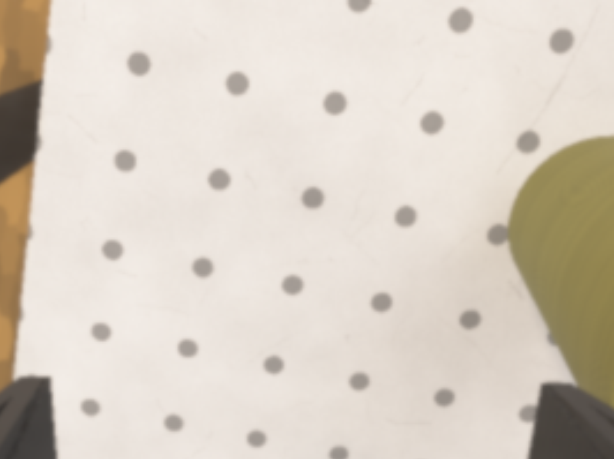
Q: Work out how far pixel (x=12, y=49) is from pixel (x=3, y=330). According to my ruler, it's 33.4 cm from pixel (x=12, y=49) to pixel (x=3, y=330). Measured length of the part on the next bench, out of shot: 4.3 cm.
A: 33.4 cm
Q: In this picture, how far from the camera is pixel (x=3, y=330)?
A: 88.5 cm
